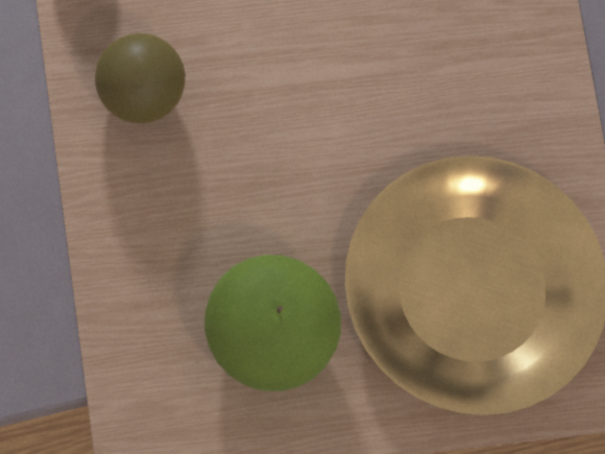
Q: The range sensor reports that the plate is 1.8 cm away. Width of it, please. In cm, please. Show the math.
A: 1.8 cm can't be right, so I'll go by the picture.
Depth ≈ 179.6 cm
Edge pixels: (382, 190), (570, 379)
Apparent span = √((570 − 382)² + (379 − 190)²) = 267 px
Focal length ≈ 2910 px
Actual span = depth × apparent span ÷ focal length = 179.6 × 267 ÷ 2910 = 16.5 cm
